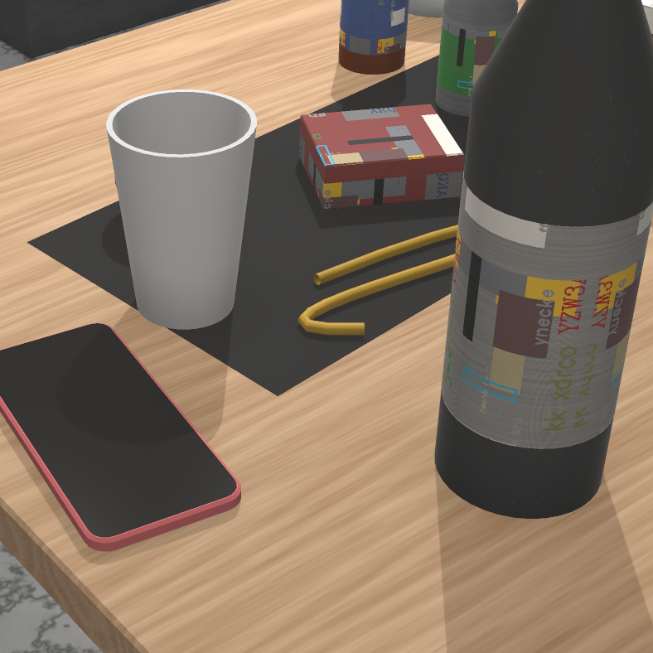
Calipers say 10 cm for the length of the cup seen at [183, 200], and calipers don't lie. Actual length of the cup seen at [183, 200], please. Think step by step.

True size = 10.0 cm (from the question)
Answer: 10.0 cm
